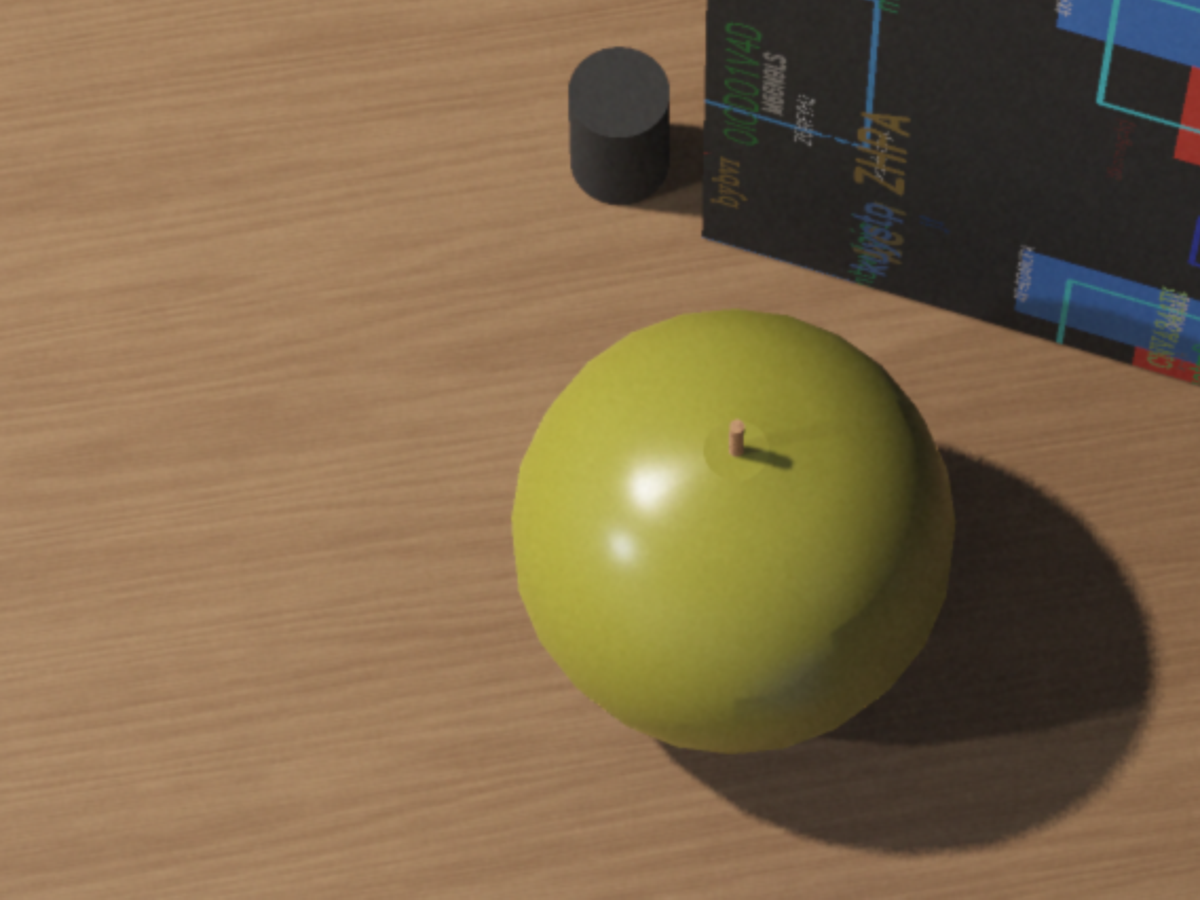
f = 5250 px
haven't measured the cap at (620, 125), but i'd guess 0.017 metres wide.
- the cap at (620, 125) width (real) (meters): 0.018
